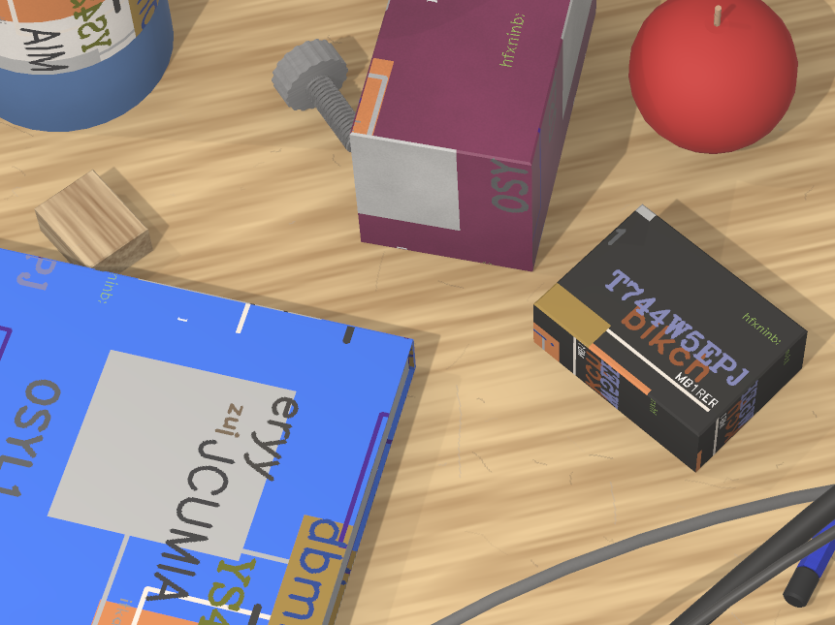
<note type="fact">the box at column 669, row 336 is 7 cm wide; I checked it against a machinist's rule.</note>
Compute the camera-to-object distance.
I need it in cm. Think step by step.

Physical size = 7.0 cm (your figure)
Opposite edges: (579, 262), (759, 408)
Size in pixels = √((759 - 579)² + (408 - 262)²) = 232 px
Focal length ≈ 2860 px
Distance = focal length · physical size / size in pixels = 2860 · 7.0 / 232 = 86.3 cm
